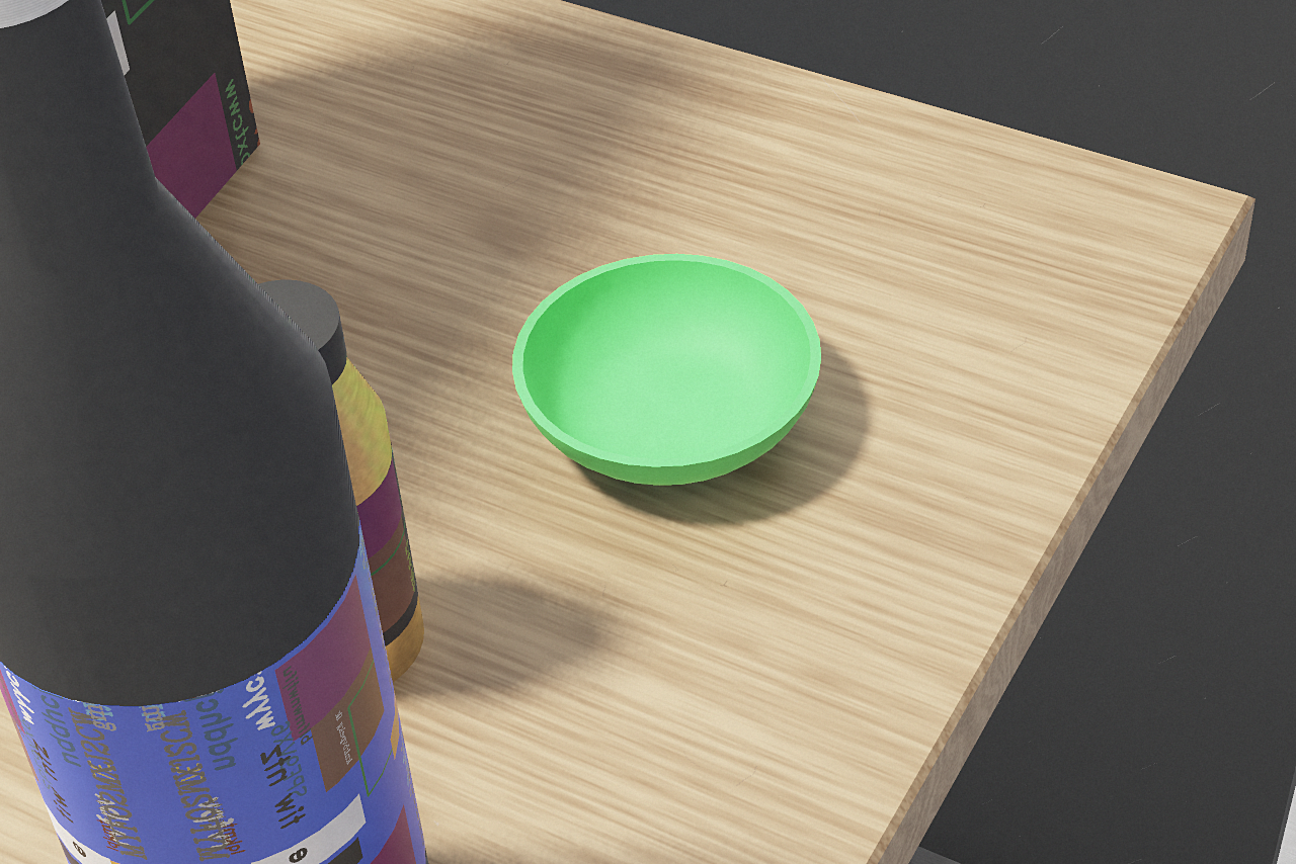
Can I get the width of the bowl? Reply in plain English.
The bowl: about 87 millimetres.
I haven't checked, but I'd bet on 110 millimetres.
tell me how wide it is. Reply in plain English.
Looks like 87 millimetres.
